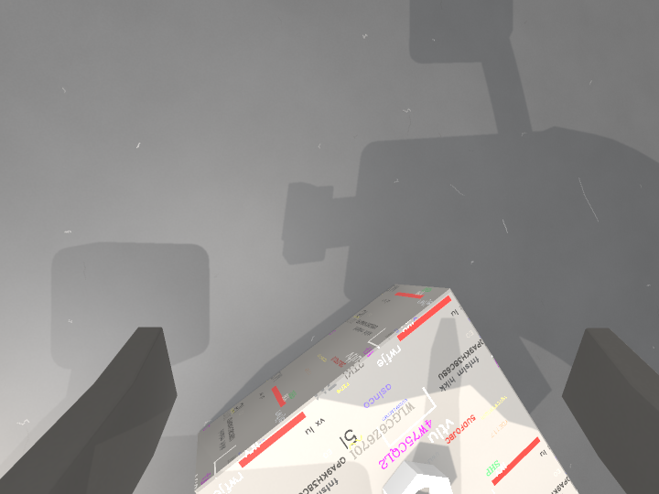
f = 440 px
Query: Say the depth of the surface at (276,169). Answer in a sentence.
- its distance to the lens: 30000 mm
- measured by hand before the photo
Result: It looks closer to 191 mm, so I'd double-check that 30000 mm.
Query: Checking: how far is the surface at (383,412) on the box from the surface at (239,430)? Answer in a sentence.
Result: The distance is about 50 mm.
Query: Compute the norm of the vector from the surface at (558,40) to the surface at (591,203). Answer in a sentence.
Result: I get 89 mm.
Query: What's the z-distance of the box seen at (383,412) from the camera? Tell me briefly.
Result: 146 mm from the camera.
